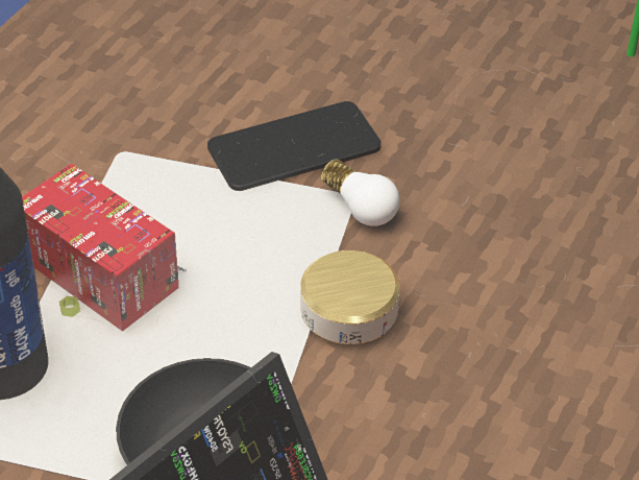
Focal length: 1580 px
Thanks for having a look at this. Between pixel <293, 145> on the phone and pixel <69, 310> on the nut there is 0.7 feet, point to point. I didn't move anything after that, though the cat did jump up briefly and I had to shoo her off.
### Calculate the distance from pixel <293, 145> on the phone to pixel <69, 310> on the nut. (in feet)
0.7 feet, going by the figure you gave.

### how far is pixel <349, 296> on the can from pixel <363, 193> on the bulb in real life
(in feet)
0.3 feet

